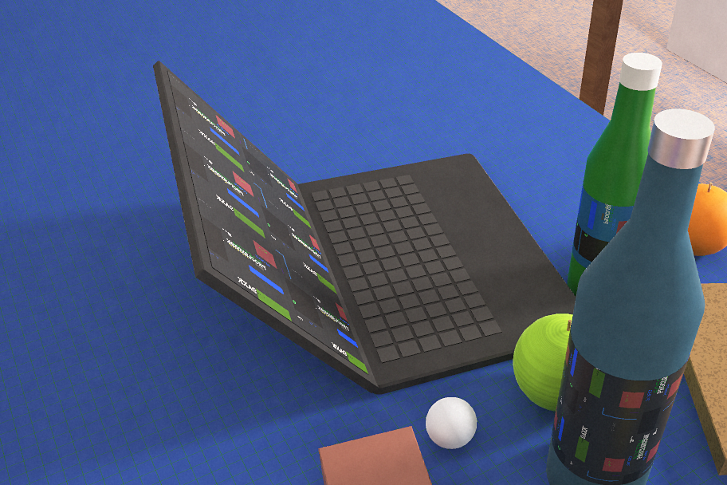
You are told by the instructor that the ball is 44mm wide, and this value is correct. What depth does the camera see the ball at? 664mm.
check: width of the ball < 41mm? No.
